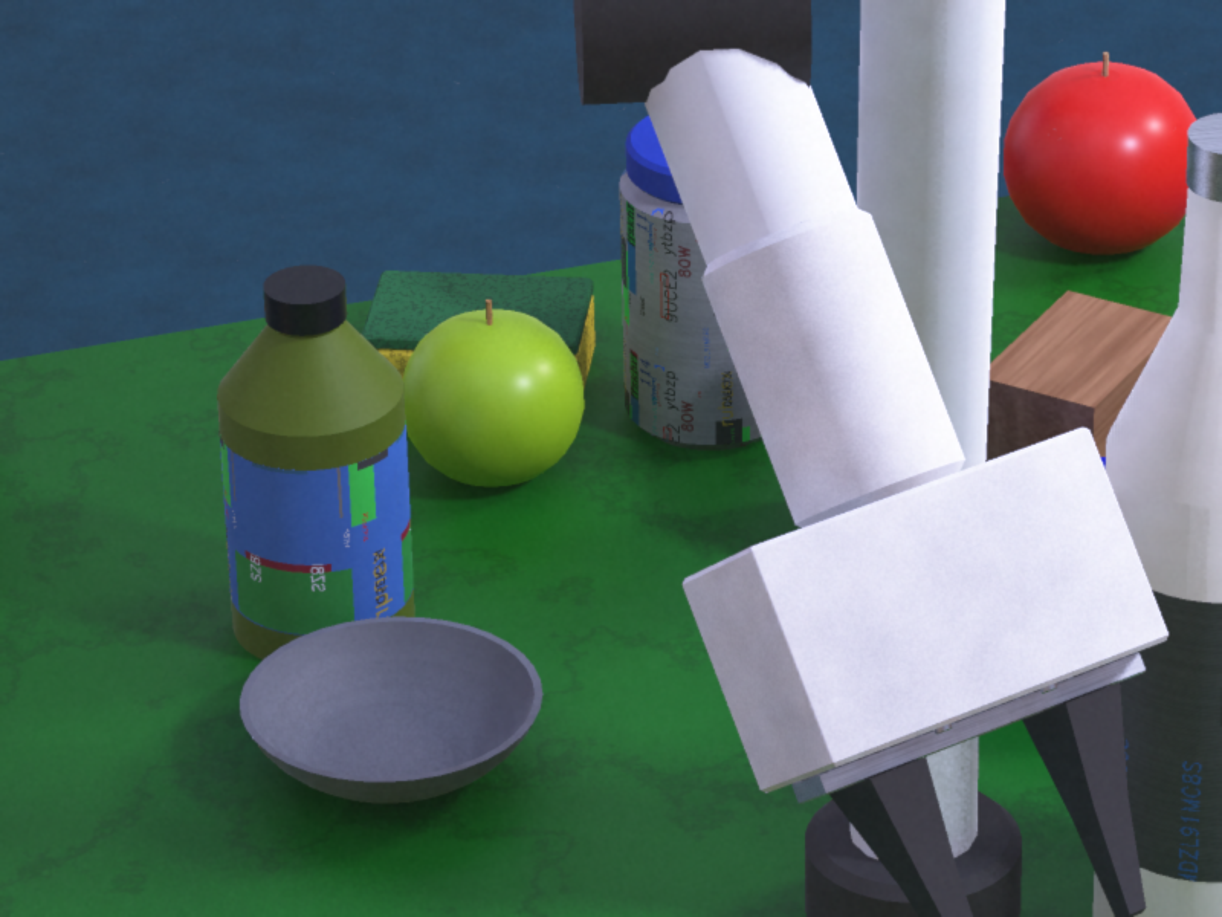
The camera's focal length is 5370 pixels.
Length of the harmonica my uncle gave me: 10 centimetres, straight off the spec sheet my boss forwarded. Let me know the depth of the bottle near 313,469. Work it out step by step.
Actual size ≈ 13.5 cm
Edges: (301, 266), (325, 626)
Size in the image = sqrt((325 - 301)^2 + (626 - 266)^2) = 361 px
Depth = focal length * actual size / size in the image = 5370 * 13.5 / 361 = 200.8 cm
